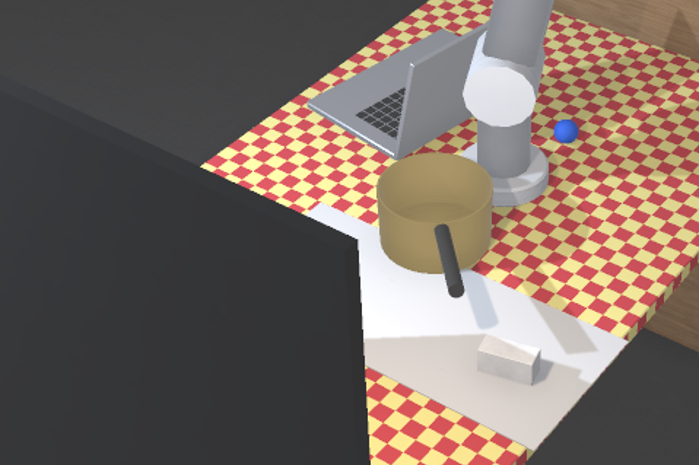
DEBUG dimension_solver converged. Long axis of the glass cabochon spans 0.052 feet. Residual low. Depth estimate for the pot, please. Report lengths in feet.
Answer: 7.7
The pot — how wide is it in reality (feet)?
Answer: 0.5
